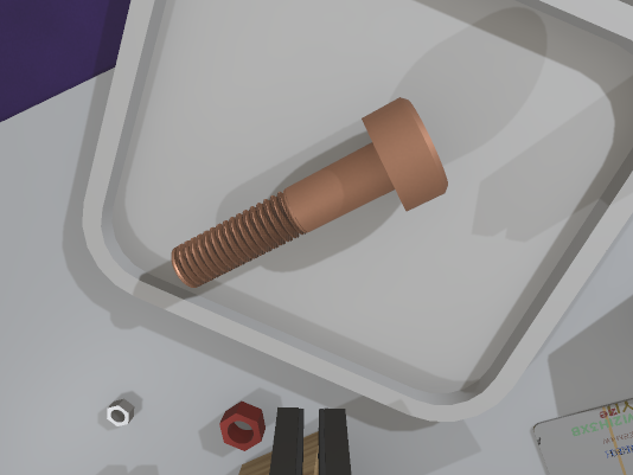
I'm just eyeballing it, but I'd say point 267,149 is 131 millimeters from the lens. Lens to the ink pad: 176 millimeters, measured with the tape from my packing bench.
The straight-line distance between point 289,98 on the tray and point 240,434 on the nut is 134 millimeters.
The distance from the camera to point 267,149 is 151 millimeters.
